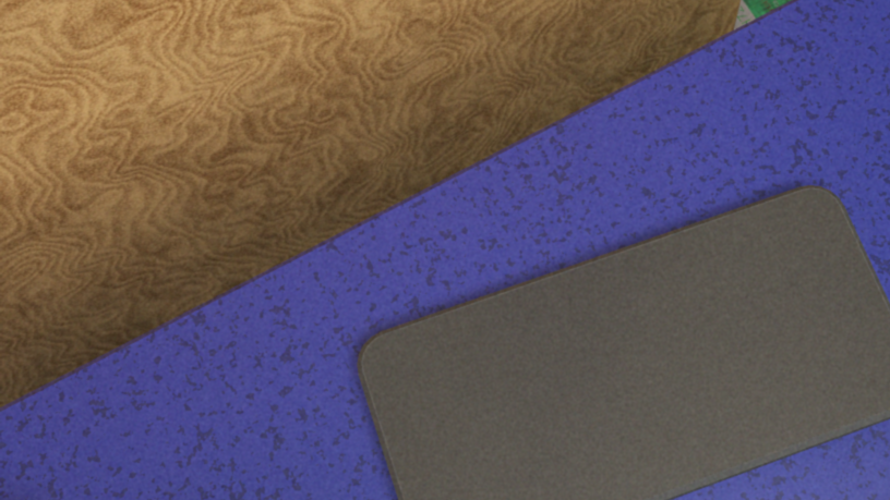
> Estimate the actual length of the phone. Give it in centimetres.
about 15.2 centimeters
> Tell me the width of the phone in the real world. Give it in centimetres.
about 7.3 centimeters
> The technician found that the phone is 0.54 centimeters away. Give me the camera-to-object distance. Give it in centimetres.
It looks closer to 38.1 centimeters, so I'd double-check that 0.54 centimeters.
